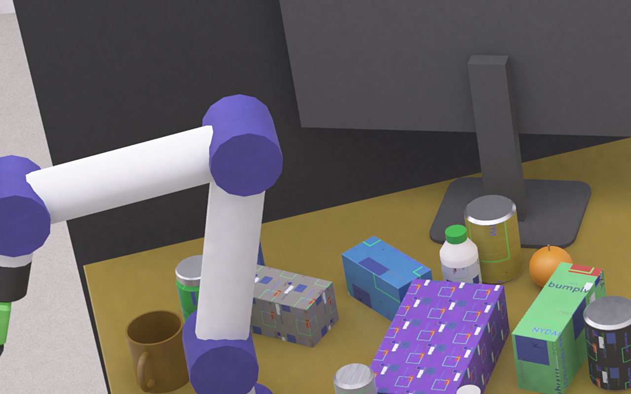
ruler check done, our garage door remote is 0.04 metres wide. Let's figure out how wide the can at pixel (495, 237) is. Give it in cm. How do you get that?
Depth ≈ 349.8 cm
Opposite edges: (473, 242), (519, 236)
Size in pixels = sqrt((519 - 473)^2 + (242 - 236)^2) = 46 px
Focal length ≈ 2460 px
True size = depth * size in pixels / focal length = 349.8 * 46 / 2460 = 6.5 cm
